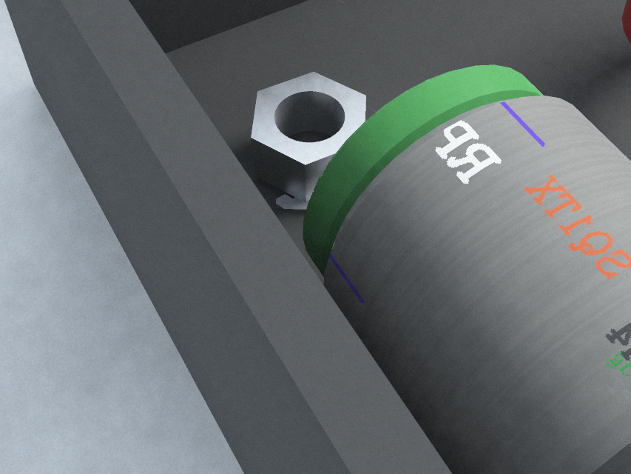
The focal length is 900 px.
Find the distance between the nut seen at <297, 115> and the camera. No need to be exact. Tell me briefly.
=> The distance between the lens and the nut seen at <297, 115> is 13 inches.
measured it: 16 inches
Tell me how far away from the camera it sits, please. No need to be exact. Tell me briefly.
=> In camera coordinates, the nut seen at <297, 115> has a depth of 16 inches.
